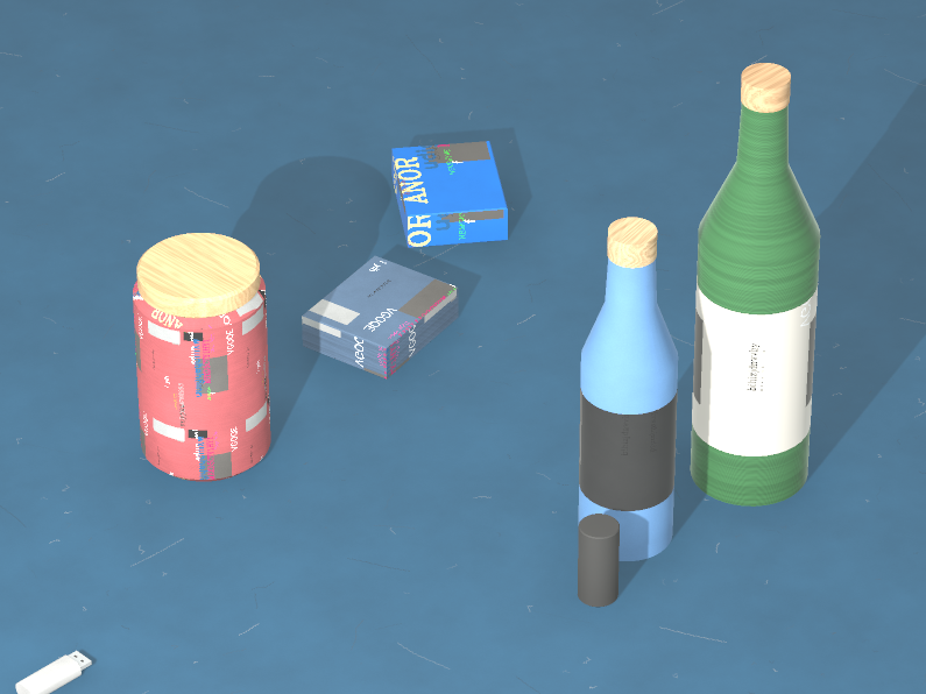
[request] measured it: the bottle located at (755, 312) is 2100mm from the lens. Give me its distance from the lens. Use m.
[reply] 2.1 m
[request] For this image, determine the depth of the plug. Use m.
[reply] About 2.05 m
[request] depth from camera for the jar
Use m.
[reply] About 2.13 m
